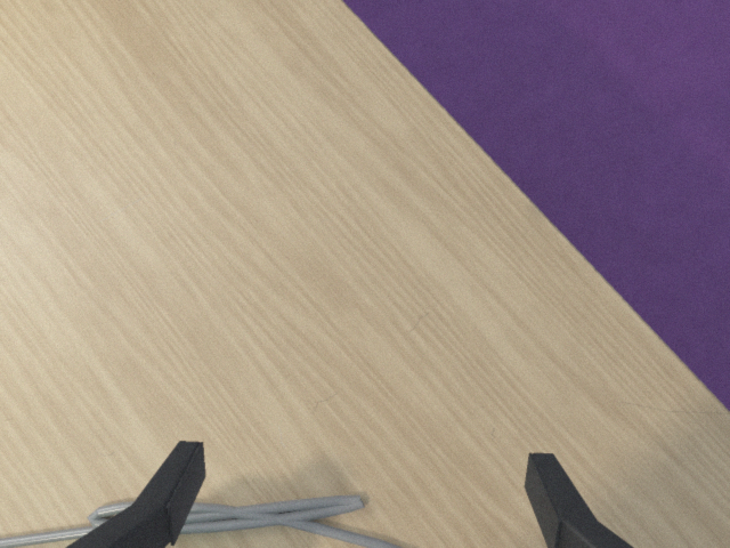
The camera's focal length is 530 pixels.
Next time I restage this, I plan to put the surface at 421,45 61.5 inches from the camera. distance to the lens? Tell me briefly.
Seen from the camera, the surface at 421,45 lies at a depth of 47.7 inches.

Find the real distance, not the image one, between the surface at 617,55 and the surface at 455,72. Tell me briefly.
As the crow flies, the surface at 617,55 to the surface at 455,72 is 14.5 inches.

